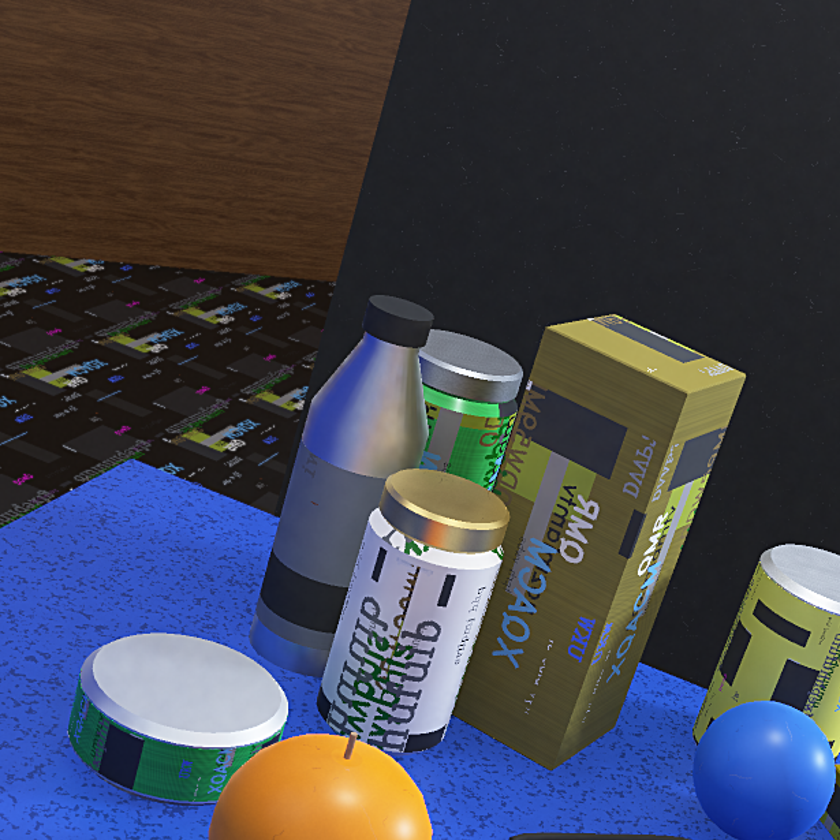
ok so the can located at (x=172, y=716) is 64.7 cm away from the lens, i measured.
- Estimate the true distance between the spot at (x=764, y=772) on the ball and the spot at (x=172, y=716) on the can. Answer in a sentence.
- I get 26 cm.
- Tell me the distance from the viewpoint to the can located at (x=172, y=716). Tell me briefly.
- 64.7 cm, as you mentioned.
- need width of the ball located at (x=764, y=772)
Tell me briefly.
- 6.5 cm wide.
